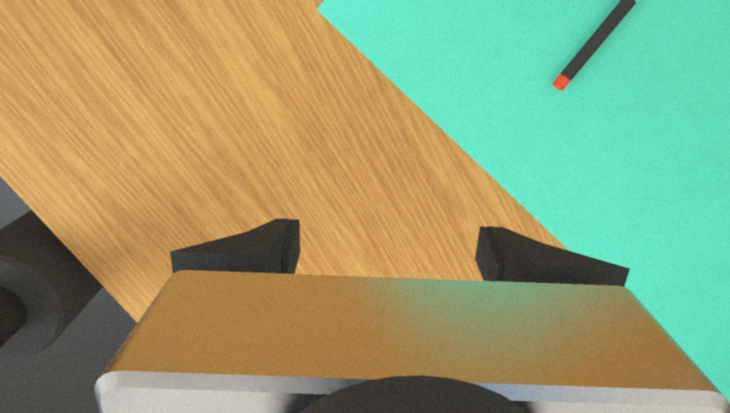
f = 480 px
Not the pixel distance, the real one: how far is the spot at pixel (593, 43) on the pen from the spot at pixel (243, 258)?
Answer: 28.4 cm
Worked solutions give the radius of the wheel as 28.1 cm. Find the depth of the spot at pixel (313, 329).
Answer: 8.6 cm
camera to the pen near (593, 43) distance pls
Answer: 30.3 cm
